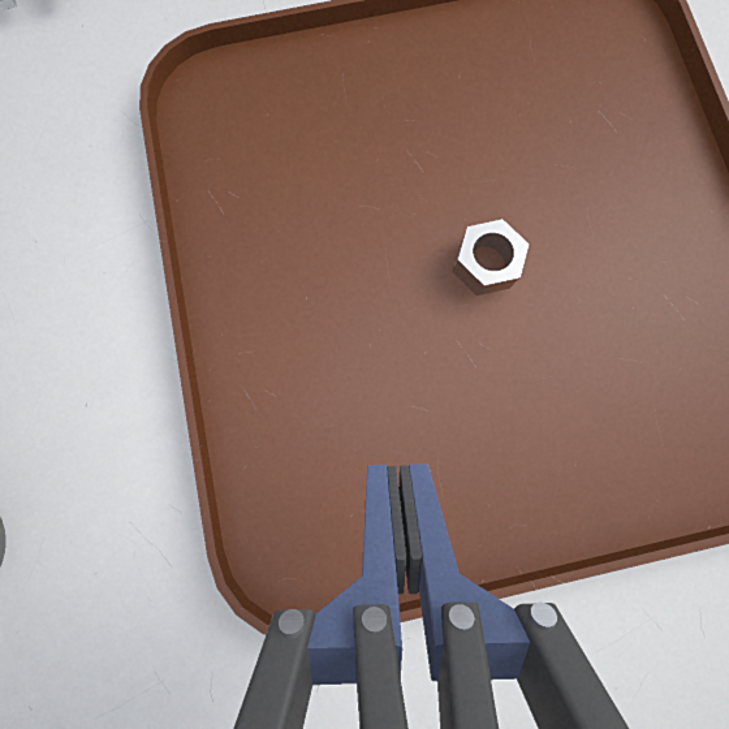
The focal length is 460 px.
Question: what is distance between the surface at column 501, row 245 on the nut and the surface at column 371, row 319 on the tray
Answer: 63 millimetres

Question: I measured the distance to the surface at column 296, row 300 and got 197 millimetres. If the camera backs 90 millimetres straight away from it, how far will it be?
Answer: 287 millimetres

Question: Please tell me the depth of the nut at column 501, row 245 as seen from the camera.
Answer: 194 millimetres

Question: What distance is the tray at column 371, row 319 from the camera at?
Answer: 195 millimetres

